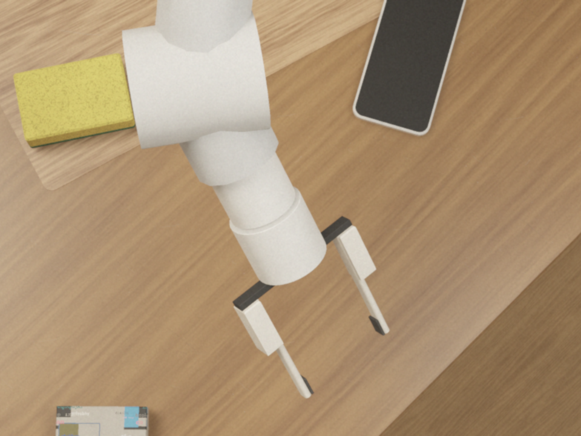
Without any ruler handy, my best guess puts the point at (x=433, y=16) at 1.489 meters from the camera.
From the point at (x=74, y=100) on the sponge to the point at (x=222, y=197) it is 0.349 meters.
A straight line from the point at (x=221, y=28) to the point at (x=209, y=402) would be 0.467 meters long.
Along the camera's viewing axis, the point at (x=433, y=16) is 1.358 meters out.
